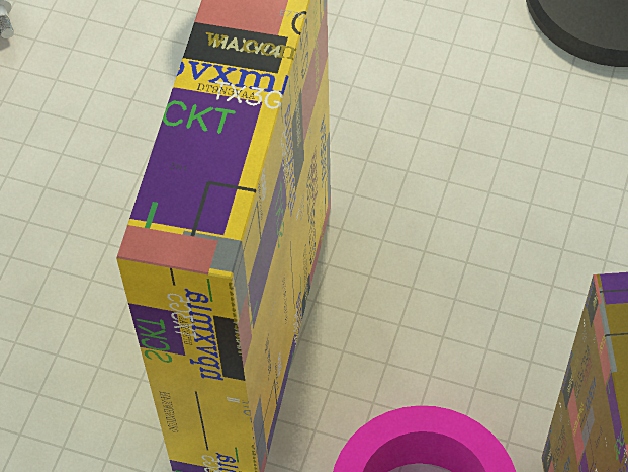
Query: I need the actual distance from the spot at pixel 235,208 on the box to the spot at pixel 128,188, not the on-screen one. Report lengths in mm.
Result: 330 mm
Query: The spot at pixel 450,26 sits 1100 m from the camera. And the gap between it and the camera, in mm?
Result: About 1097 mm, going by the photo. Is 1100 m a typo?
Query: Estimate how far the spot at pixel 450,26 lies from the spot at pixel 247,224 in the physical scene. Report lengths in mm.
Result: 436 mm
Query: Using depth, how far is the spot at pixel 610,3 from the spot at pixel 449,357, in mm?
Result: 304 mm
